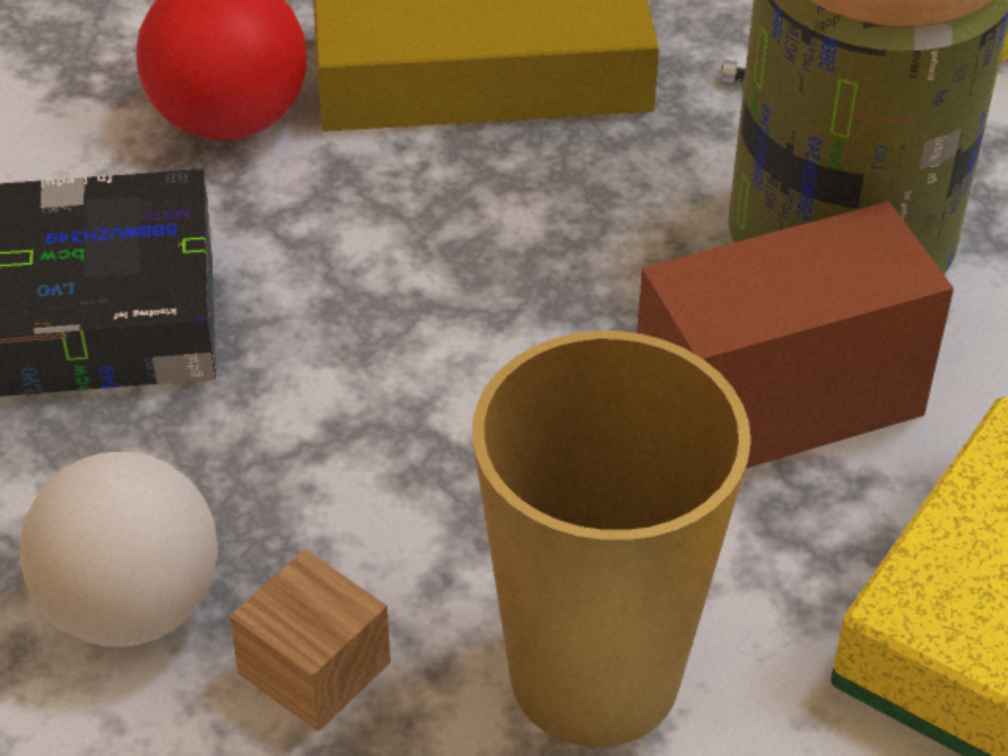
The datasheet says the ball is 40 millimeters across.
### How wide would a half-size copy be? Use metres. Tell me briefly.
Going by the figure you gave, it's 0.02 meters.

